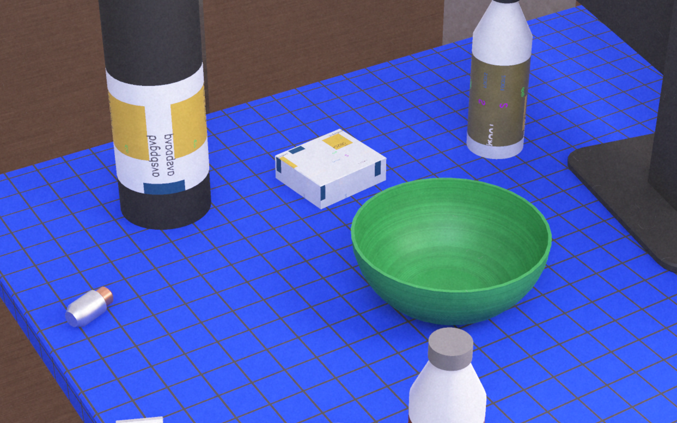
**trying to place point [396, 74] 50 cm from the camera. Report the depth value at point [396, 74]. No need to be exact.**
approximately 157 cm

